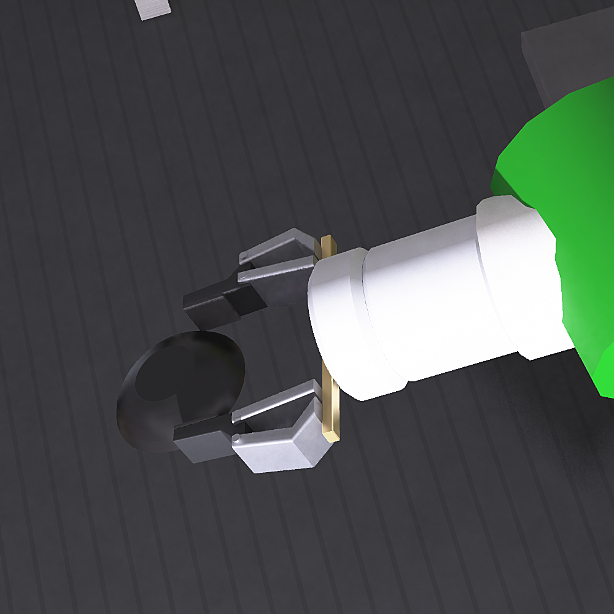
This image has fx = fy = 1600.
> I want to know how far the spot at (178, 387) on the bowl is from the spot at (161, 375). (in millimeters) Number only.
16
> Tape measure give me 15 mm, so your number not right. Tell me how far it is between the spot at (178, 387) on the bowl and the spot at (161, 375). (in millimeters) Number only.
15
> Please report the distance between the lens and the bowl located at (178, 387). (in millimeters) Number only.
778
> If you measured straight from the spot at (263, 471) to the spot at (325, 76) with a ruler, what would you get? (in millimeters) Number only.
1325
